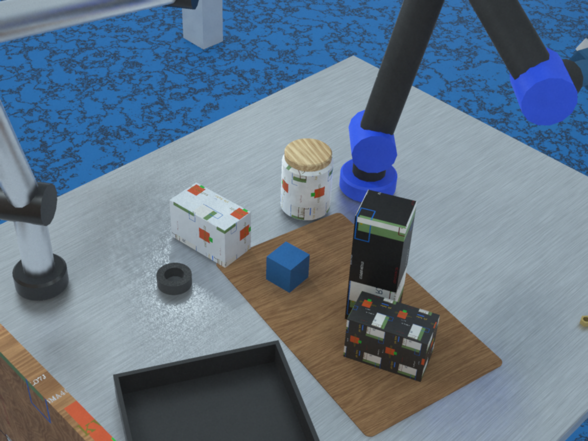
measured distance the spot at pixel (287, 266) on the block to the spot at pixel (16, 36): 55 cm.
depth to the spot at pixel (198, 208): 151 cm.
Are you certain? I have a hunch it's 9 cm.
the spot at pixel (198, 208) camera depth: 151 cm.
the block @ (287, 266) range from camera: 146 cm.
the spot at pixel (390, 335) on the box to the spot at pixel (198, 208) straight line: 40 cm.
